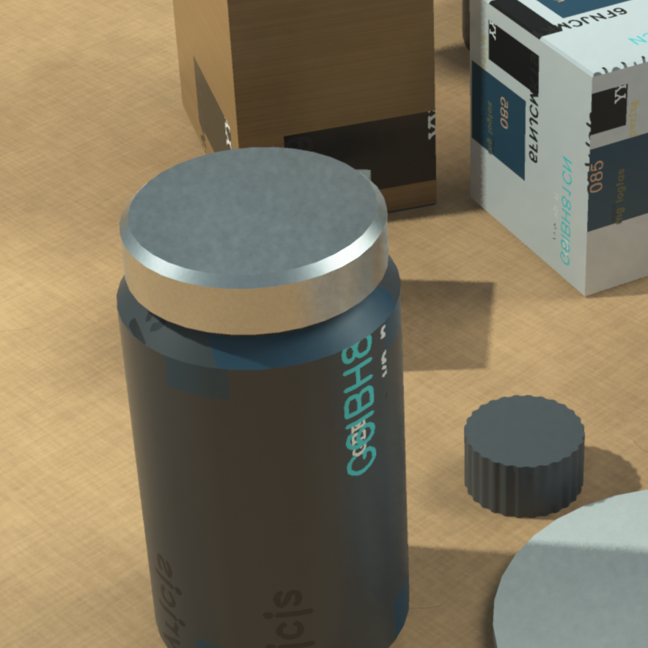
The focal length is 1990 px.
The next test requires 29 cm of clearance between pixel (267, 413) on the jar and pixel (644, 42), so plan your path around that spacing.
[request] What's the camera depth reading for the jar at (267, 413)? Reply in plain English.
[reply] In camera coordinates, the jar at (267, 413) has a depth of 40.8 cm.
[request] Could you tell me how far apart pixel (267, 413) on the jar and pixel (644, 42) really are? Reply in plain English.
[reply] Straight-line distance, pixel (267, 413) on the jar to pixel (644, 42): 21.2 cm.
